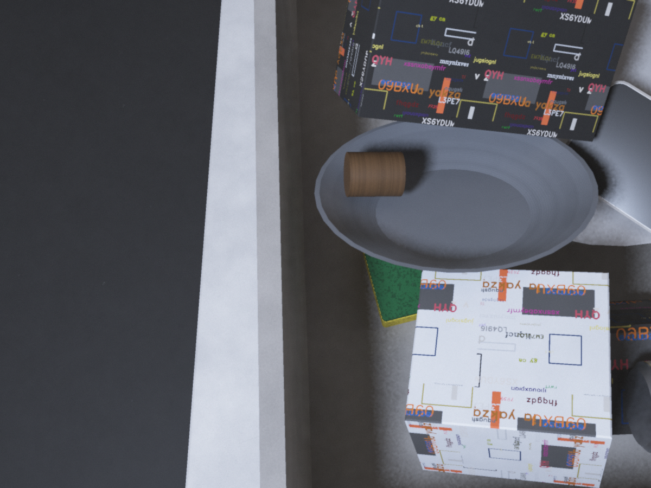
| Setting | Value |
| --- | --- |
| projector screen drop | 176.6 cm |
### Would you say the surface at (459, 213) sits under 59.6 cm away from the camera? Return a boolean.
True

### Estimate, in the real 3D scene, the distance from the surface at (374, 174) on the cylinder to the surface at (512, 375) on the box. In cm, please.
I'd say 15 cm.

